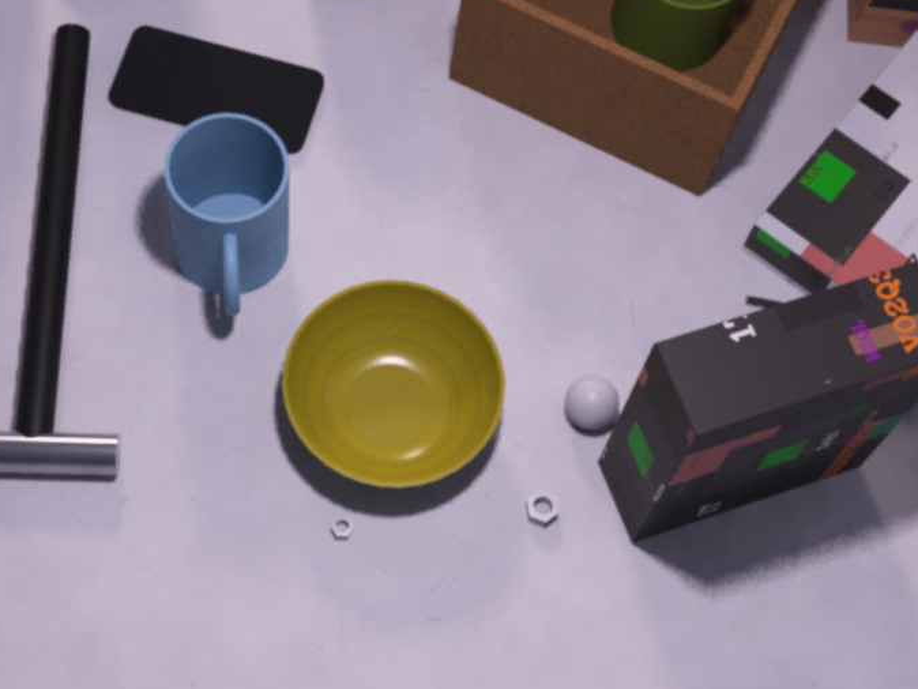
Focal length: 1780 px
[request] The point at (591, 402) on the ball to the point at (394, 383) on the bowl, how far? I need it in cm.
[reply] They're about 13.2 centimeters apart.
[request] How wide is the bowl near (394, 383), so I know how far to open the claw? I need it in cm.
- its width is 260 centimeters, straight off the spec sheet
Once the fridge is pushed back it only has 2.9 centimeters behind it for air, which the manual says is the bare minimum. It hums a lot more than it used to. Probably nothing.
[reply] 260 centimeters can't be right. It looks like about 14.3 centimeters.
